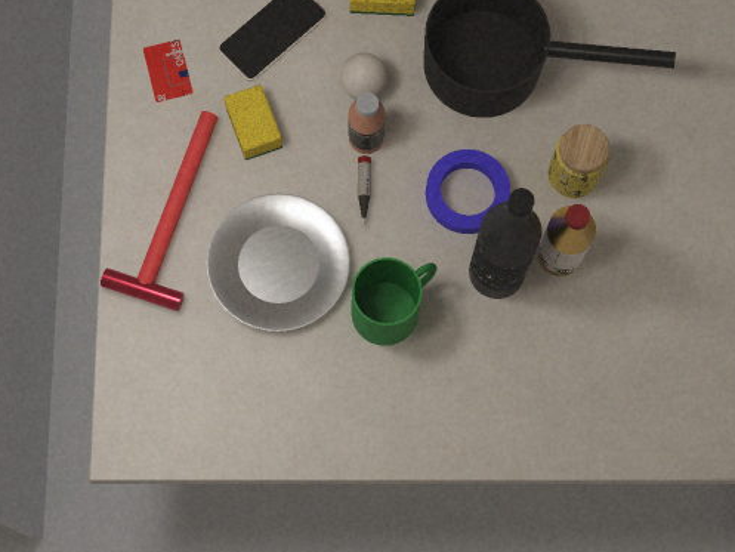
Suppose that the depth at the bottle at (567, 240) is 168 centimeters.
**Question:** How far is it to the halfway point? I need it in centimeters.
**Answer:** 84

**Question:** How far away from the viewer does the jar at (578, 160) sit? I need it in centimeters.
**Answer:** 173

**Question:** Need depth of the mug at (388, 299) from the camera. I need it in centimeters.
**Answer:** 178

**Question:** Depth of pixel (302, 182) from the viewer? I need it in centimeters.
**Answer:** 182

